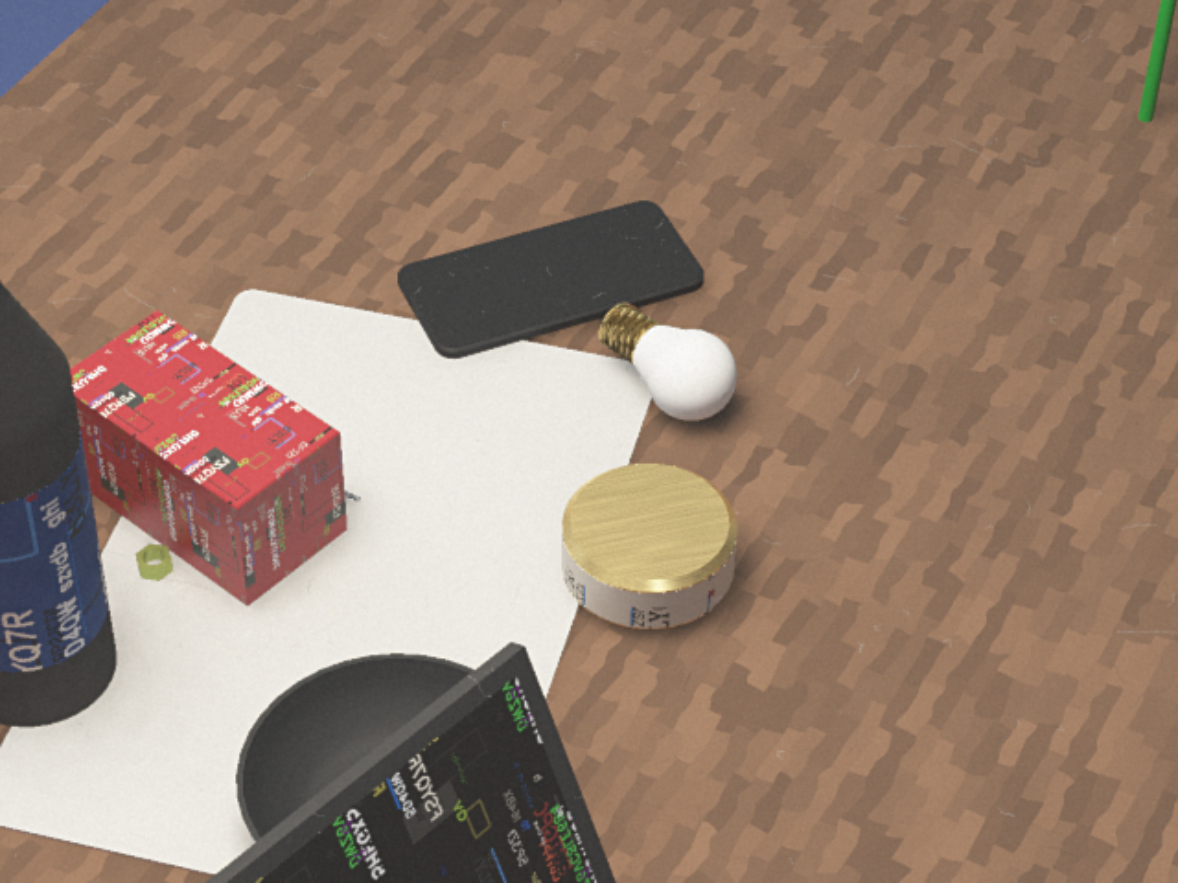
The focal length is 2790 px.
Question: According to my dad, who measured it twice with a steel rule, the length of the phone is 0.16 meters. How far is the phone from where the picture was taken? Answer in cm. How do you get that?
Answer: Real span: about 16.0 cm, as given
Opposite edges: (417, 315), (682, 240)
Span in the image = sqrt((682 - 417)^2 + (315 - 240)^2) = 275 px
Depth = focal length * real span / span in the image = 2790 * 16.0 / 275 = 162.3 cm
